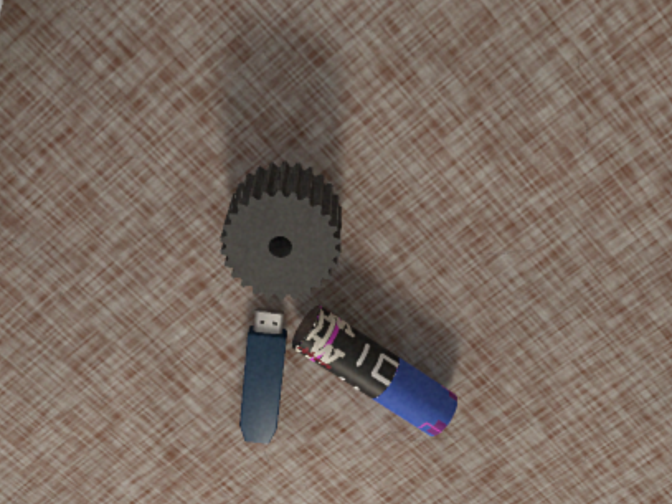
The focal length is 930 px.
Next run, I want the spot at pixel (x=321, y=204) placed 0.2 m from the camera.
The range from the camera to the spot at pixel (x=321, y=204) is 0.233 m.
